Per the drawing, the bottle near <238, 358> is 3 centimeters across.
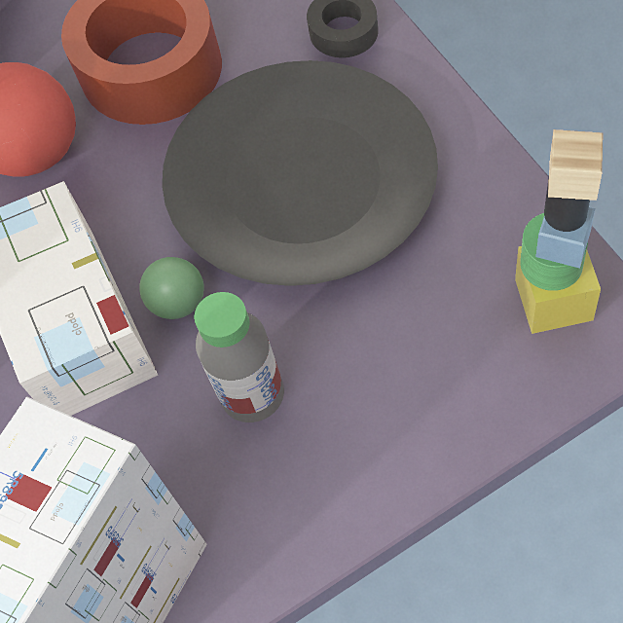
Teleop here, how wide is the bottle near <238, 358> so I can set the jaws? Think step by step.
Actual span = 3.0 cm (your figure)
No estimate is needed, so the answer is 3.0 cm.
